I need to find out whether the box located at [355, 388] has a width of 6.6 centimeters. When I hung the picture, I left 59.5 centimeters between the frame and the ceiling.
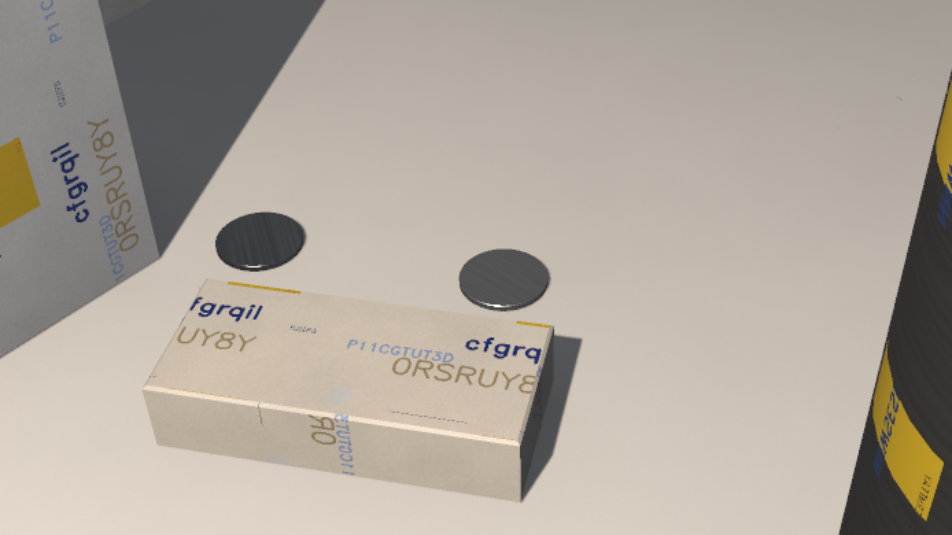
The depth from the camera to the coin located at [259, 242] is 38.9 centimeters.
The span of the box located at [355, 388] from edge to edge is 4.5 centimeters.
